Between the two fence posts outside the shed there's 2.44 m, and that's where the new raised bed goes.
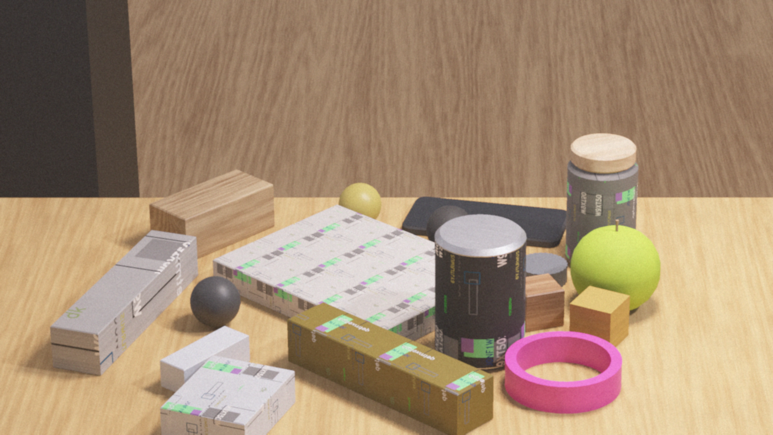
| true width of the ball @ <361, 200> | 0.04 m. |
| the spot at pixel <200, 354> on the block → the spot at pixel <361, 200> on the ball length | 0.31 m. |
